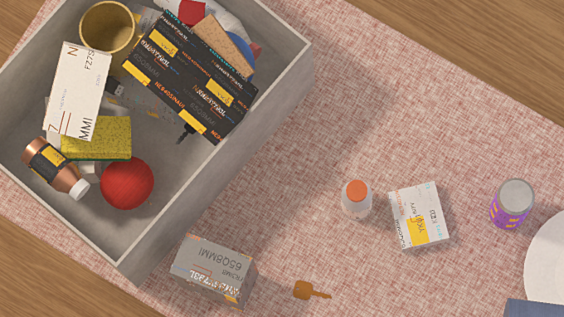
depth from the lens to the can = 225 centimeters.
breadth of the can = 5 centimeters.
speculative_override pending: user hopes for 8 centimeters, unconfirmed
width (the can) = 5 centimeters.
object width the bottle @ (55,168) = 4 centimeters.
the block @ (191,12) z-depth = 227 centimeters.
